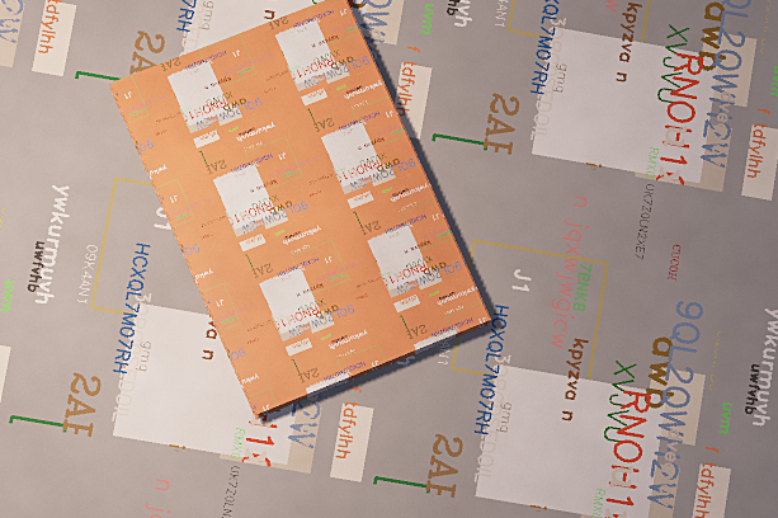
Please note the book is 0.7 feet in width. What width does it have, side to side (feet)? 0.7 feet
